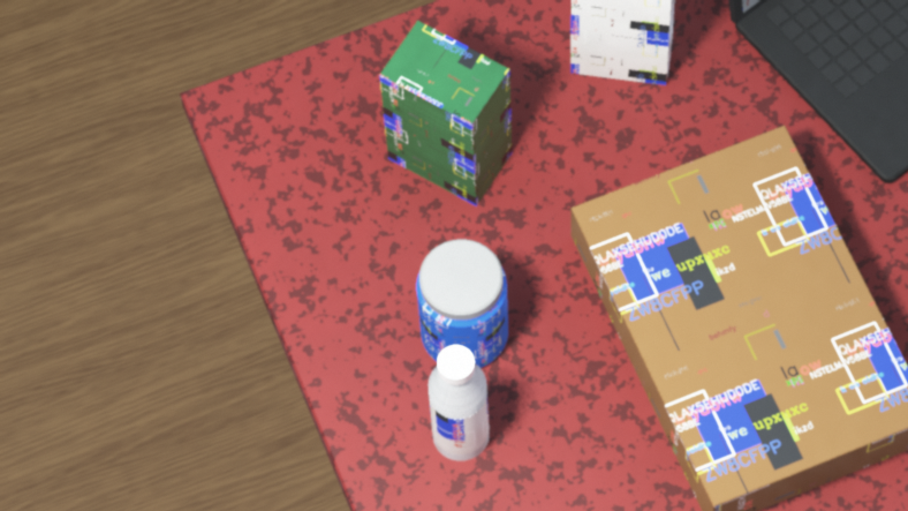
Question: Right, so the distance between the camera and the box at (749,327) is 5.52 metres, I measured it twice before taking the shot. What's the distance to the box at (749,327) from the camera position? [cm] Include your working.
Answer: Depth = 552.0 cm (your figure)
No estimate is needed, so the answer is 552.0 cm.
